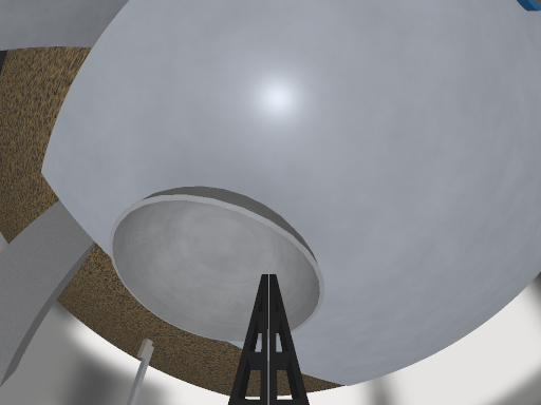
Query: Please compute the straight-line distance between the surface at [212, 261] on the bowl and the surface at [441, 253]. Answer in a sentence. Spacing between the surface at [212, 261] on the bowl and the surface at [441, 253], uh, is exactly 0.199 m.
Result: The segment joining the surface at [212, 261] on the bowl and the surface at [441, 253] has a length of 0.199 m.
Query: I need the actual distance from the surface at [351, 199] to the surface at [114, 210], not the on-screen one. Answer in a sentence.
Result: The Euclidean distance from the surface at [351, 199] to the surface at [114, 210] measures 0.173 m.
